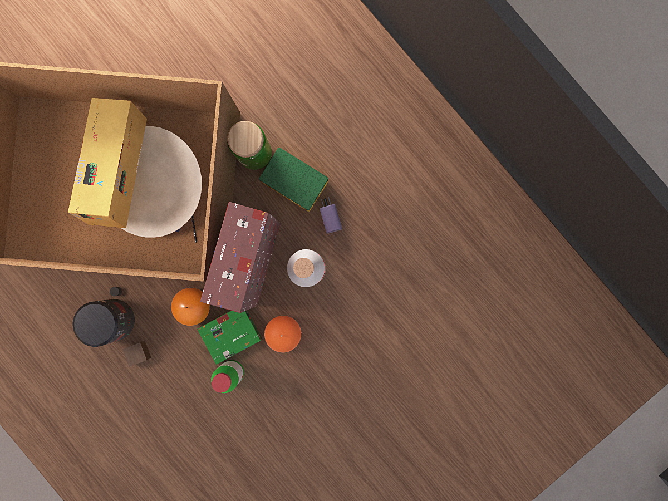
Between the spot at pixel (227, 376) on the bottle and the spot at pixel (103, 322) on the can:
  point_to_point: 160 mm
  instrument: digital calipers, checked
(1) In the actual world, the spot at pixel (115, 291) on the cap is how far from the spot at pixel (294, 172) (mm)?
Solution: 271 mm
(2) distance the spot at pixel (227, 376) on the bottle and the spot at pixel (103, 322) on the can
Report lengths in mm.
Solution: 160 mm
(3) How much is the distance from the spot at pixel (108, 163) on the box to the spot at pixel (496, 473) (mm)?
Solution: 609 mm
